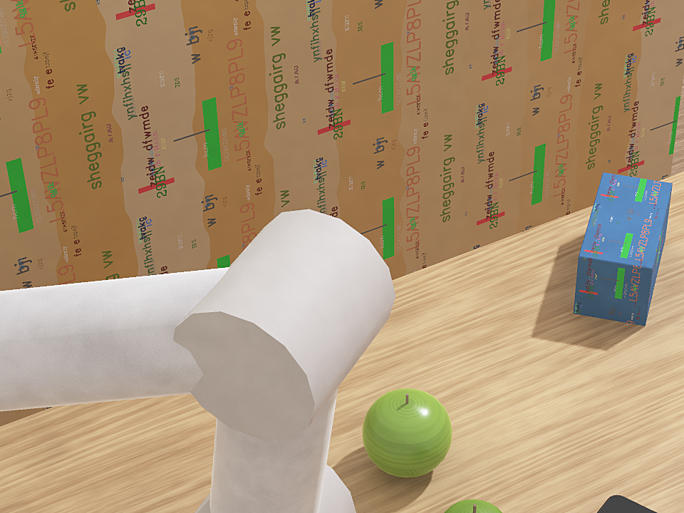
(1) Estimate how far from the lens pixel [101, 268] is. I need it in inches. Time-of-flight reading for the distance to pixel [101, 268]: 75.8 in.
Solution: 75.8 in
